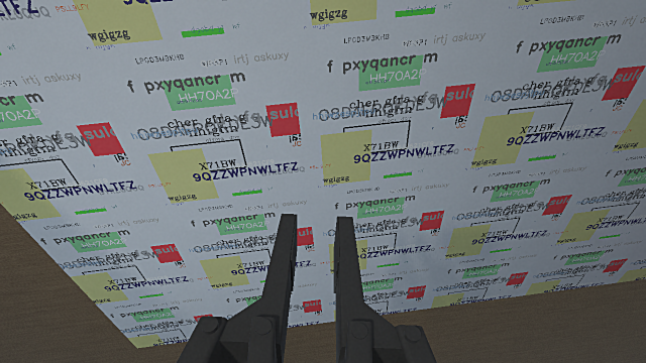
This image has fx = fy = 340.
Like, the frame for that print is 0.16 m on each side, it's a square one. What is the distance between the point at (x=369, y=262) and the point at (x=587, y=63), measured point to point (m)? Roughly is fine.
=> 0.47
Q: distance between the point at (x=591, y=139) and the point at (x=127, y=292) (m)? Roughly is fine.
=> 0.86
